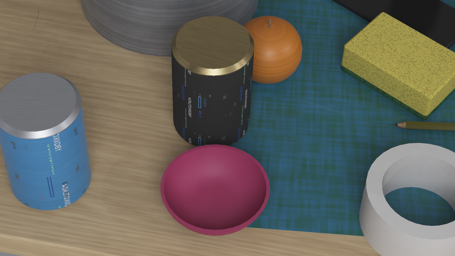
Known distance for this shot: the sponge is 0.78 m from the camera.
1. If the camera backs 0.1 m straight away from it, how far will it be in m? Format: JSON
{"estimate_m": 0.88}
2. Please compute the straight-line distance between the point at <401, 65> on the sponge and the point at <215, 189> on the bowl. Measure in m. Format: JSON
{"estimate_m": 0.182}
